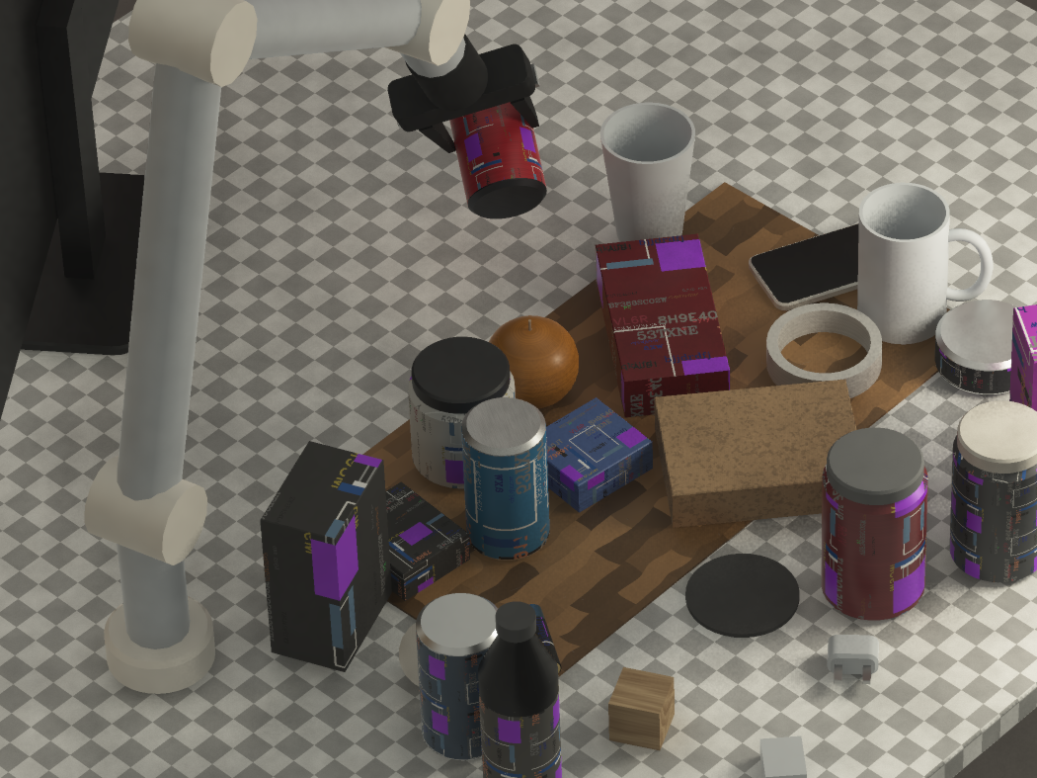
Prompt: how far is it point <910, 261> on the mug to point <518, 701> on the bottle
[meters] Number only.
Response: 0.61

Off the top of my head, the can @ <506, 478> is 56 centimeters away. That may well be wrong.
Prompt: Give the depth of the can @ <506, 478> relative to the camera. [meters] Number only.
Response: 4.33

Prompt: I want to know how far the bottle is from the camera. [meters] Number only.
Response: 4.11

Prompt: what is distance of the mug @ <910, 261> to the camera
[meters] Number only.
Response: 4.51

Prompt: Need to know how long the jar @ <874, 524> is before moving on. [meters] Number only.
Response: 0.15

